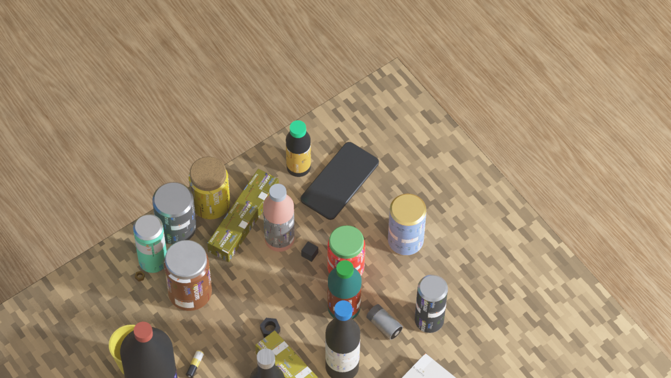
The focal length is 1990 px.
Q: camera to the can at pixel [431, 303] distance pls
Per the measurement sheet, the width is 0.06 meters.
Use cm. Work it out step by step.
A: Actual size = 6.0 cm (given)
Edges: (416, 302), (446, 305)
Apparent size = √((446 − 416)² + (305 − 302)²) = 30 px
Depth = focal length × actual size ÷ apparent size = 1990 × 6.0 ÷ 30 = 398.0 cm
